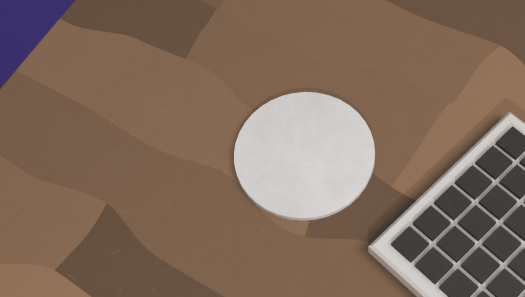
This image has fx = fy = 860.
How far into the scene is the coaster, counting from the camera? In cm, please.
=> 56.3
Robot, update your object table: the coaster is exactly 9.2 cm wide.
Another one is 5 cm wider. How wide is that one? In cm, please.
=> 14.2
